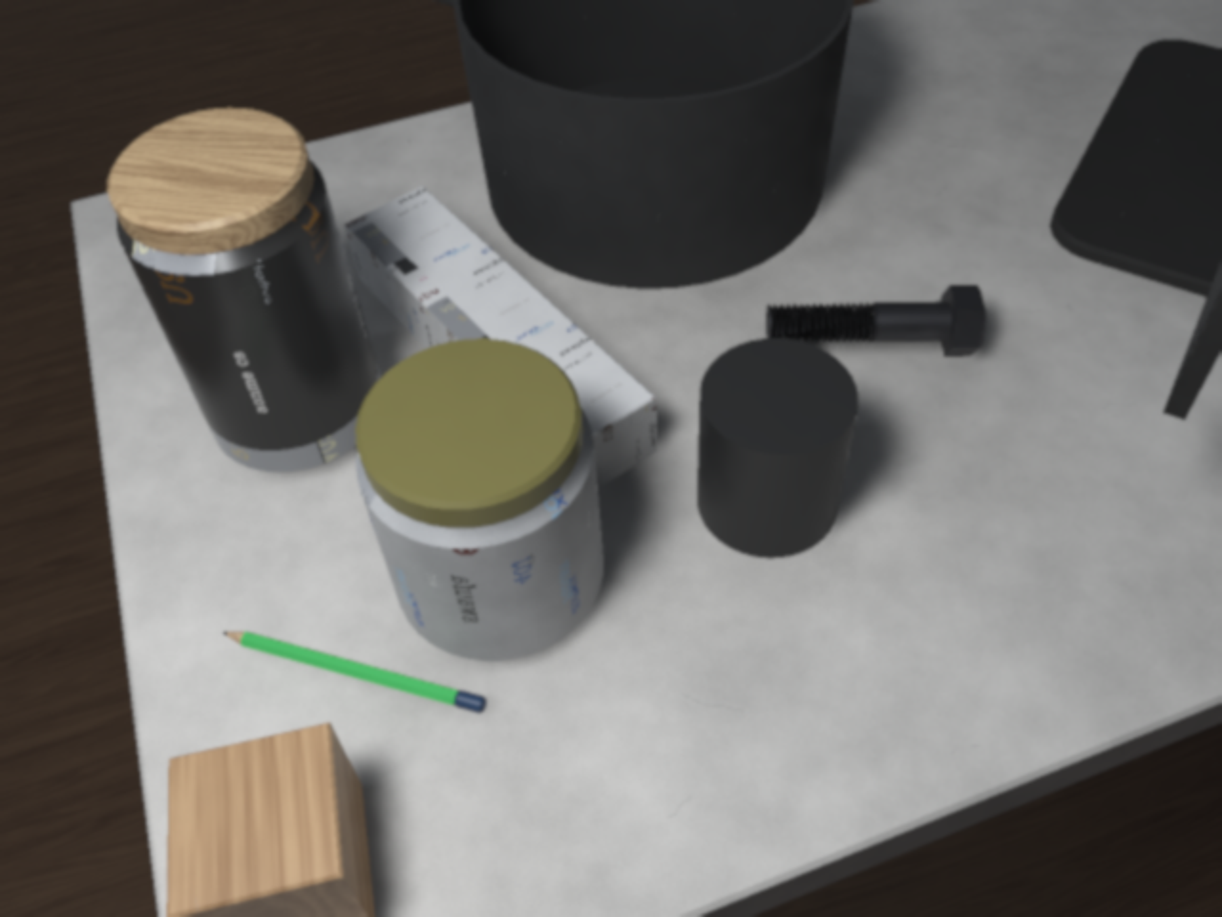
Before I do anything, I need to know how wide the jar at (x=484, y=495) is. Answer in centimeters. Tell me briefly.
The physical width of the jar at (x=484, y=495) comes out to 8.3 centimetres.
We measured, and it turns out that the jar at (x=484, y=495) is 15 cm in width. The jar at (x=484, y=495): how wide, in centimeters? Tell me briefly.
For the jar at (x=484, y=495), the width is 15 centimetres.
